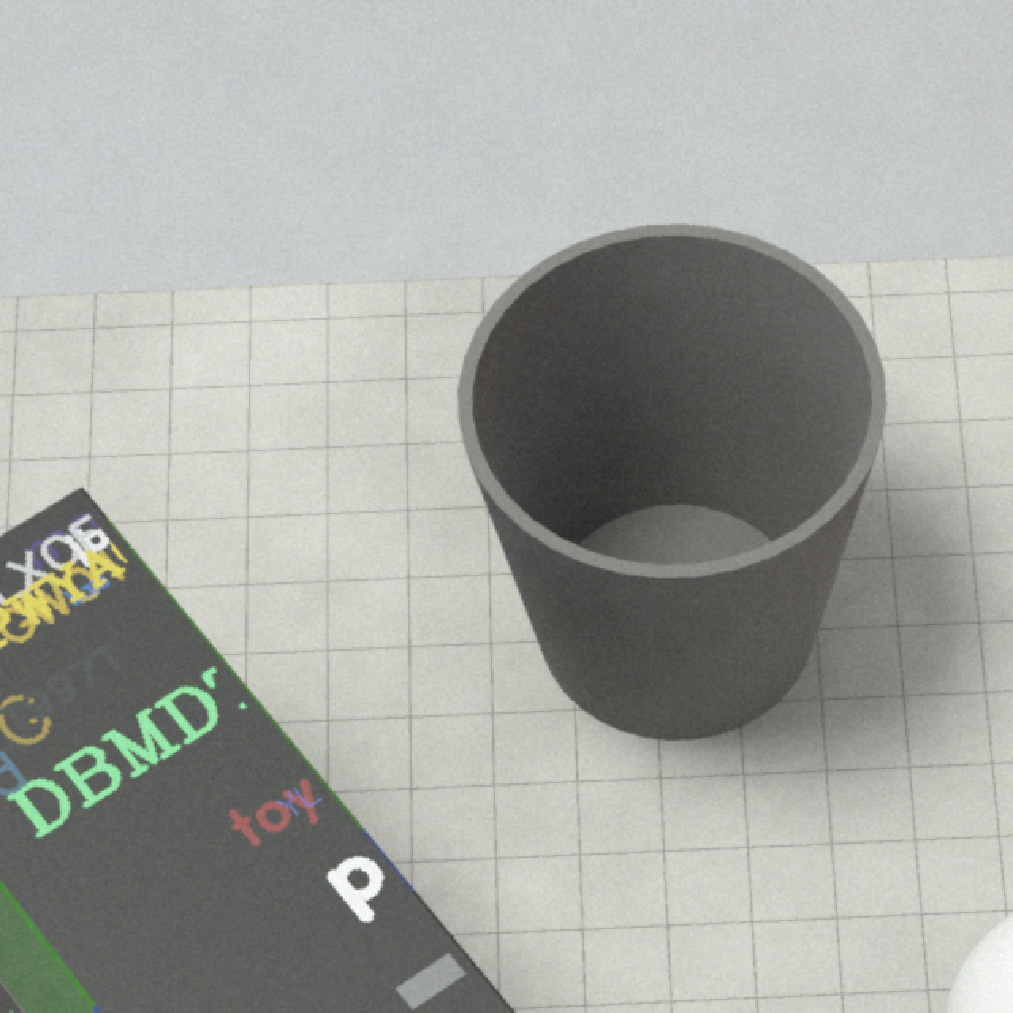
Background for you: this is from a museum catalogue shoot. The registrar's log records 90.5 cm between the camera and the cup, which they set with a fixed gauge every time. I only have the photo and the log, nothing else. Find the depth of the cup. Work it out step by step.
Distance = 90.5 cm (as stated)
So the depth is 90.5 cm.
